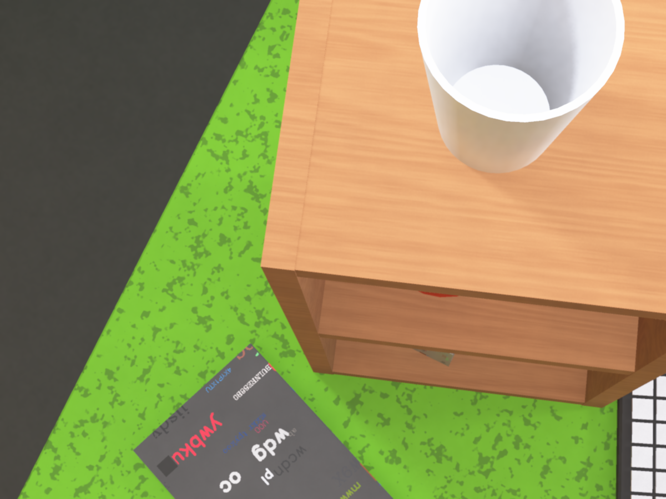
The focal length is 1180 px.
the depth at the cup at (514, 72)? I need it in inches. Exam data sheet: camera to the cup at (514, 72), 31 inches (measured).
According to the information above, 31 inches.
